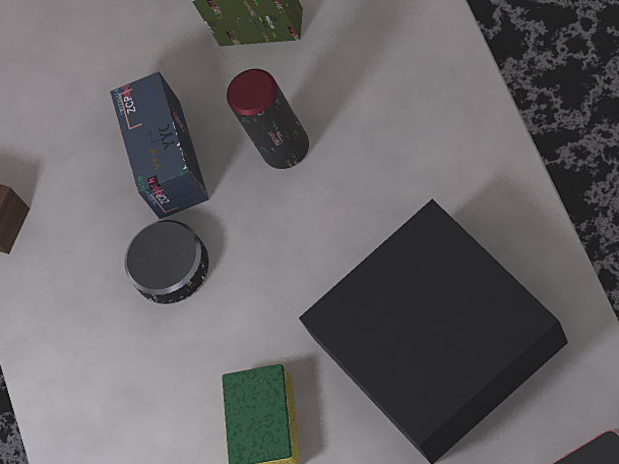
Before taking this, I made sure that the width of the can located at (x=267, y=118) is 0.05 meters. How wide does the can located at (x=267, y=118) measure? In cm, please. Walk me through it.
Actual size = 5.0 cm (your figure)
No estimate is needed, so the answer is 5.0 cm.
